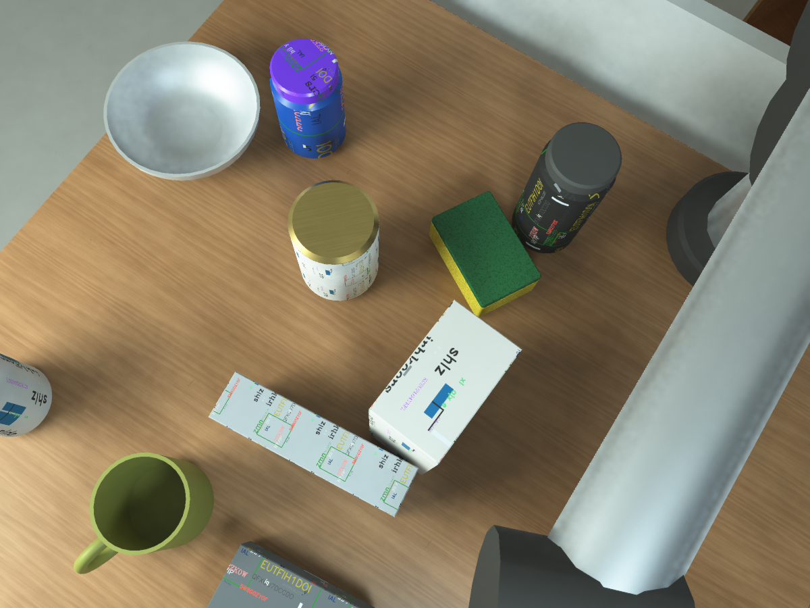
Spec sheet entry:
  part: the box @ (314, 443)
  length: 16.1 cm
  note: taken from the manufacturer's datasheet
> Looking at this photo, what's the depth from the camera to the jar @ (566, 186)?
53.9 cm
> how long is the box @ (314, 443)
16.1 cm
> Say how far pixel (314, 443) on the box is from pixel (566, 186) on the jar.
28 cm
